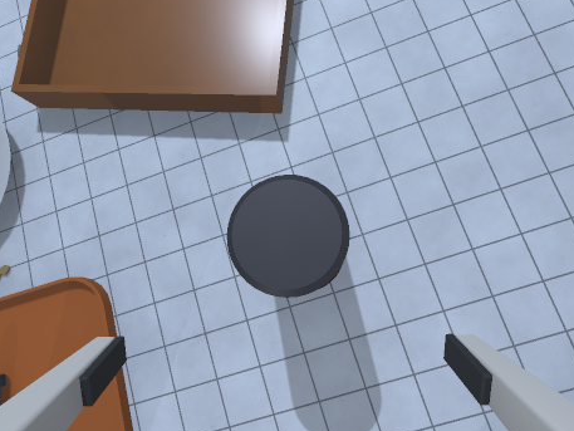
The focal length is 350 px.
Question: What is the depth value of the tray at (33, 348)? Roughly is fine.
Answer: Around 32 centimetres.

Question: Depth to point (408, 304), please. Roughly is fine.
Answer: Around 28 centimetres.

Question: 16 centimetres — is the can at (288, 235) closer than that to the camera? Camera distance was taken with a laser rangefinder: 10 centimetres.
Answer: Yes.

